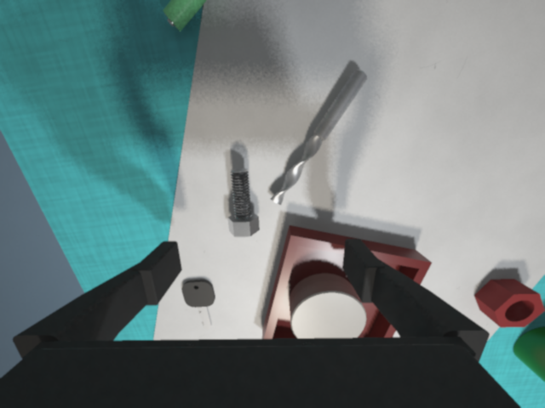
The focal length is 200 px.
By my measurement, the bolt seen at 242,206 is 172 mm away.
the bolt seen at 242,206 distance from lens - 172 mm
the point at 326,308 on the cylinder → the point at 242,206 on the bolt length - 123 mm
